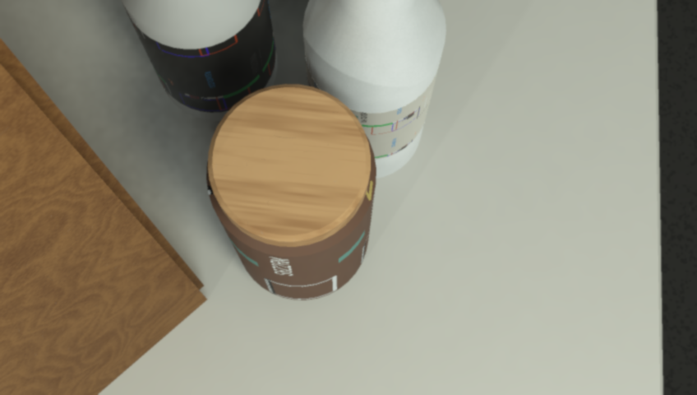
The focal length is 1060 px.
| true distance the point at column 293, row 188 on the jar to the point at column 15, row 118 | 181 millimeters |
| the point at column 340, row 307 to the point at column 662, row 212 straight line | 937 millimeters |
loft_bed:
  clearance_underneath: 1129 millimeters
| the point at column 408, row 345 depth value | 551 millimeters |
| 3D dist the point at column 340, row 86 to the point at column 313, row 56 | 17 millimeters |
